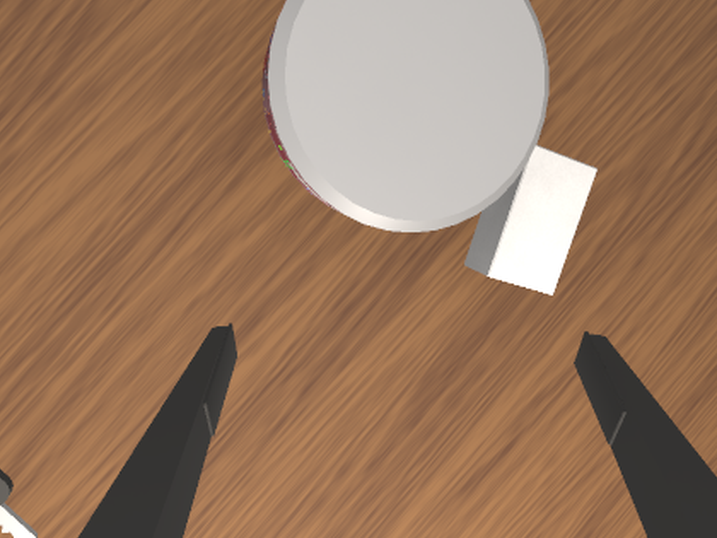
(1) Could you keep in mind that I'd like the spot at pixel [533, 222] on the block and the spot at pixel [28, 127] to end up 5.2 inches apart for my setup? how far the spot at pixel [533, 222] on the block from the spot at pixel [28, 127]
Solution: About 6.4 inches.
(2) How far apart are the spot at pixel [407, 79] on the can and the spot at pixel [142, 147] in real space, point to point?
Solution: About 3.3 inches.
